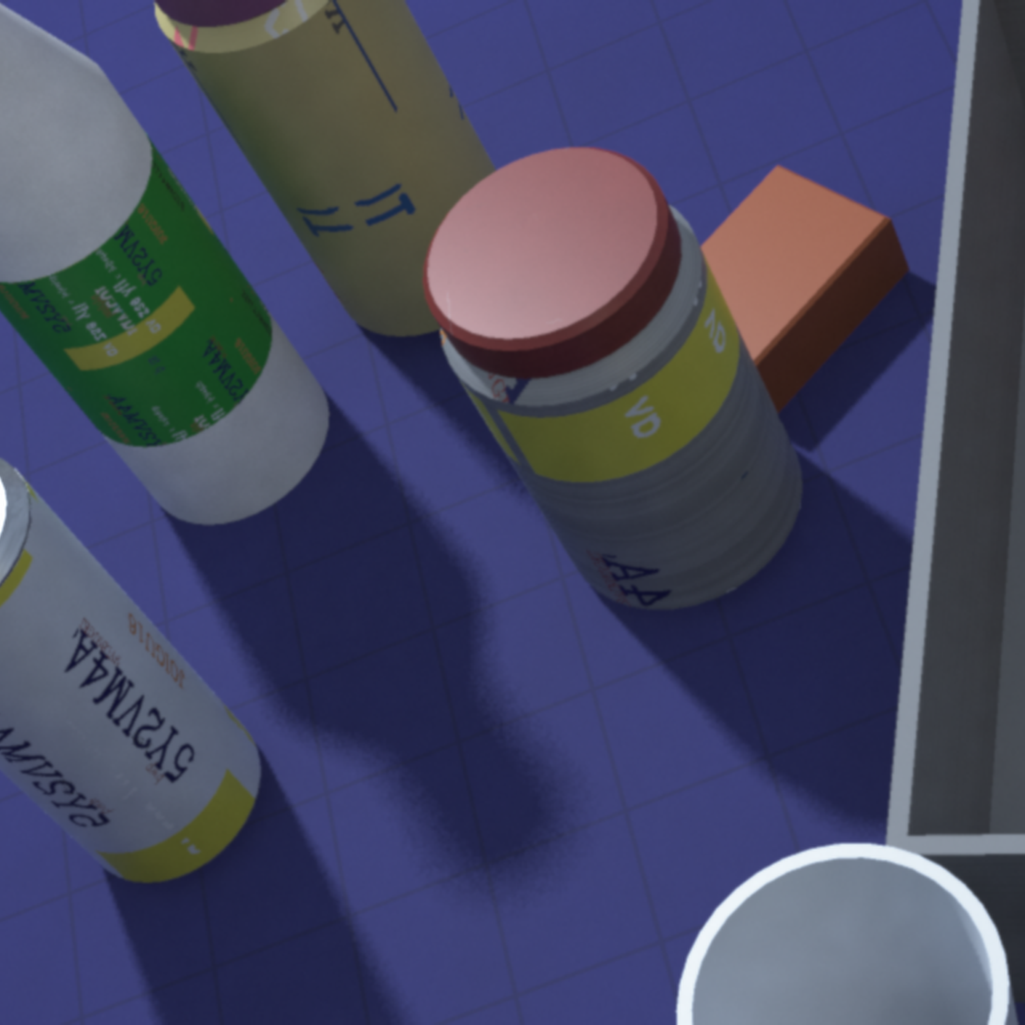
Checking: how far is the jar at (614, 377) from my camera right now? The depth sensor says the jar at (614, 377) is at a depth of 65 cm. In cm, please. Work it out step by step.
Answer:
Depth ≈ 65.0 cm (as stated)
There's nothing to calculate: the depth is 65.0 cm.
